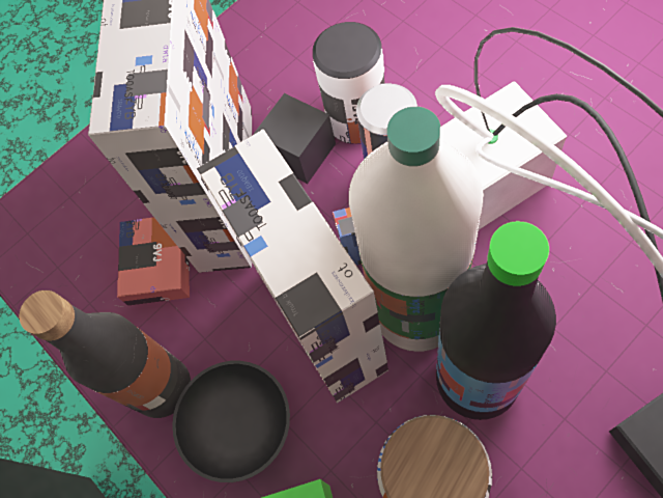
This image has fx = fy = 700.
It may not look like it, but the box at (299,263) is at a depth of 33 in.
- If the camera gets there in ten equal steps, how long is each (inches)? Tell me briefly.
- That comes to 3.3 in.
